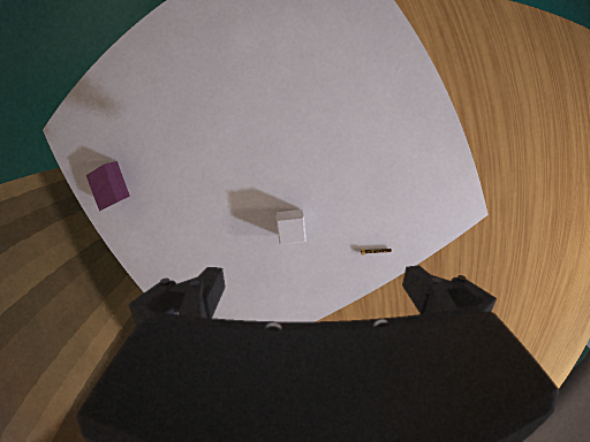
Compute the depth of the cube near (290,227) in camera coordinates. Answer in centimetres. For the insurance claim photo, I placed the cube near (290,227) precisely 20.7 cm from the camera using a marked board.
20.7 cm.
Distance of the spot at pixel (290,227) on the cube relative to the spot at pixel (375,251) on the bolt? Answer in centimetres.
Around 8.9 cm.
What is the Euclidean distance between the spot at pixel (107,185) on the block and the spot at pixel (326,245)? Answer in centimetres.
Around 21 cm.
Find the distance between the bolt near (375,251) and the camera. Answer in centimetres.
Around 23.8 cm.
